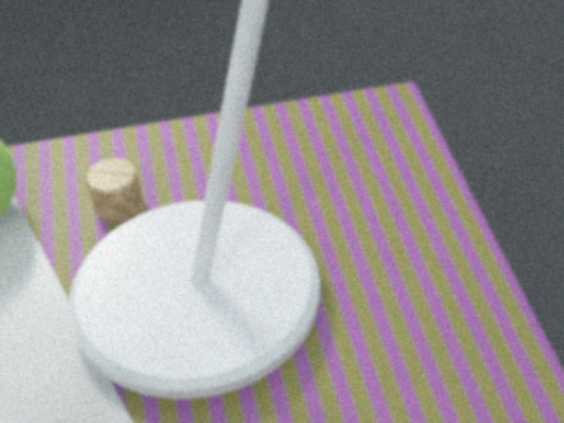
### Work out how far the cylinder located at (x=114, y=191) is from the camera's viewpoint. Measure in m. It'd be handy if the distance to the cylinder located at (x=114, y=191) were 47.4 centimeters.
0.593

